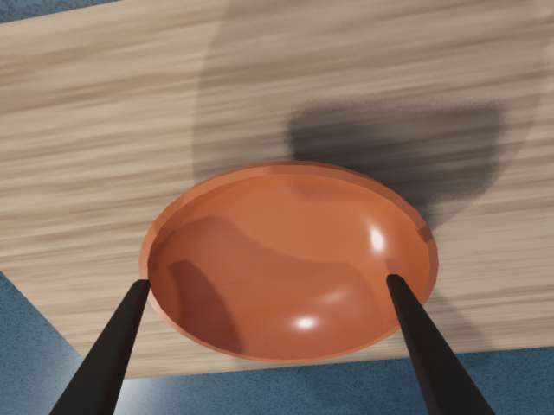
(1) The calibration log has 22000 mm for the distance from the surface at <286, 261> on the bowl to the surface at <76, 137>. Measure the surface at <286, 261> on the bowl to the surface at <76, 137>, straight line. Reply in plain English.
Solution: It looks closer to 94 mm, so I'd double-check that 22000 mm.
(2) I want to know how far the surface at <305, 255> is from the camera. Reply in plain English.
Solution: 158 mm from the camera.
